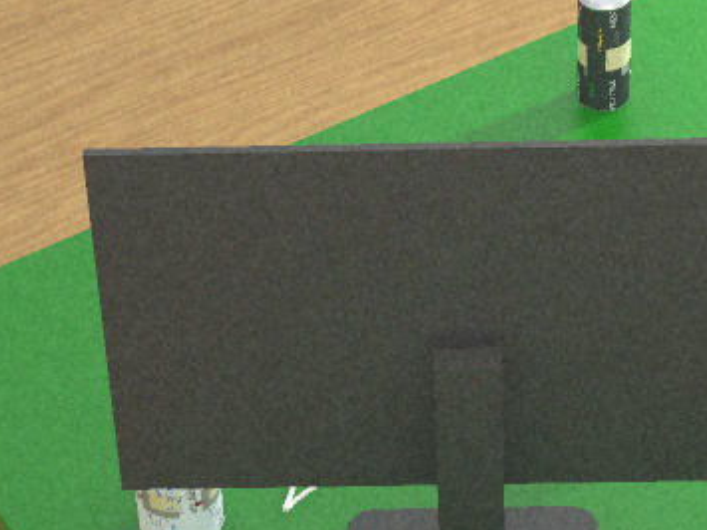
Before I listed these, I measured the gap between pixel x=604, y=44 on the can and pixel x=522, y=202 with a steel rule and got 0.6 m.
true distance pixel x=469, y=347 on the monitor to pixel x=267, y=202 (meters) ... 0.2
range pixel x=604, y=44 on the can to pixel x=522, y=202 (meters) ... 0.6
